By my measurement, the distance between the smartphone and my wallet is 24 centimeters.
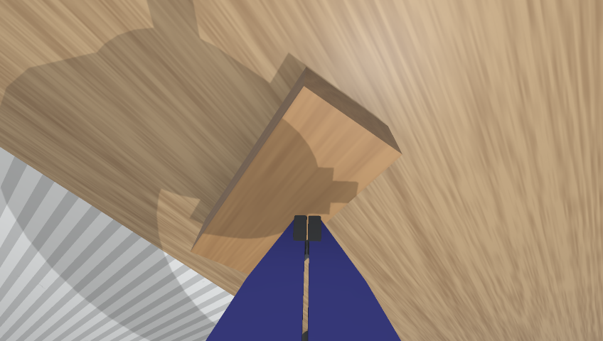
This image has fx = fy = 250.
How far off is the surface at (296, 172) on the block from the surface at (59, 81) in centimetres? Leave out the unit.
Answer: 13.4
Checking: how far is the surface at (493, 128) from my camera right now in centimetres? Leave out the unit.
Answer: 13.8
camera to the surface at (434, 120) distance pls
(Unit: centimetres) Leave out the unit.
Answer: 13.6
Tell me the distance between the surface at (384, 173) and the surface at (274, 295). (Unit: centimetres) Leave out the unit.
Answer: 10.2
